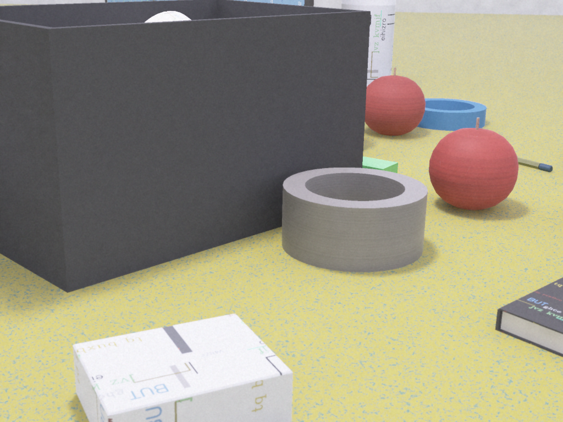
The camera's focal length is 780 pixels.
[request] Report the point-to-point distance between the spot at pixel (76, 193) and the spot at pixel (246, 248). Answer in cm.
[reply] 14.8cm
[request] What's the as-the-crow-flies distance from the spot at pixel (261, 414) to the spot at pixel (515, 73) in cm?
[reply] 131.1cm
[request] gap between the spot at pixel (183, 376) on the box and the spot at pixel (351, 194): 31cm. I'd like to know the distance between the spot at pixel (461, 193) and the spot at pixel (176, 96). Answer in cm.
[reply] 27.2cm
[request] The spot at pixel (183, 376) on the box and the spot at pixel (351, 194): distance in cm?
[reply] 31cm
